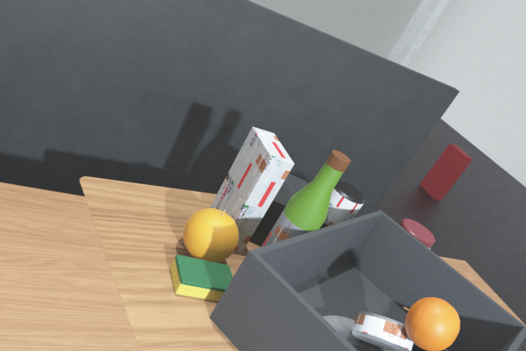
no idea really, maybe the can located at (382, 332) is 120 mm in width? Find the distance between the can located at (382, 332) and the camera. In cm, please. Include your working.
Physical span ≈ 4.2 cm
Edge pixels: (379, 346), (388, 318)
Span in pixels = √((388 - 379)² + (346 - 318)²) = 29 px
Focal length ≈ 540 px
Distance = focal length · physical span / span in pixels = 540 · 4.2 / 29 = 78.2 cm
